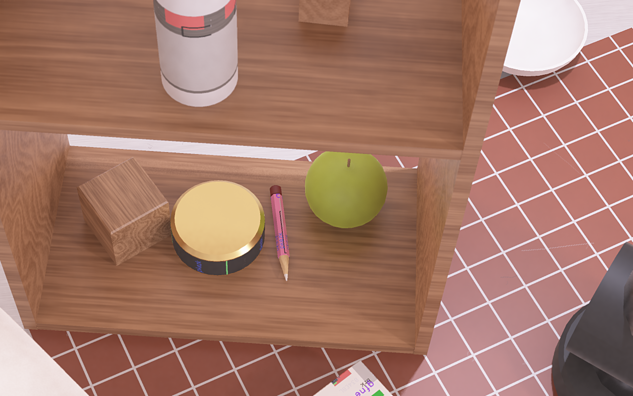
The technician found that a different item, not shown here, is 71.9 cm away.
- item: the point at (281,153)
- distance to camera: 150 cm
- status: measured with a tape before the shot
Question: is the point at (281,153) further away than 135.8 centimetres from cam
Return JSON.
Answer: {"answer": true}

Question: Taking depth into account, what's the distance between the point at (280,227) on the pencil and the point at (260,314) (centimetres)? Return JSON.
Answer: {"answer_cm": 10.5}

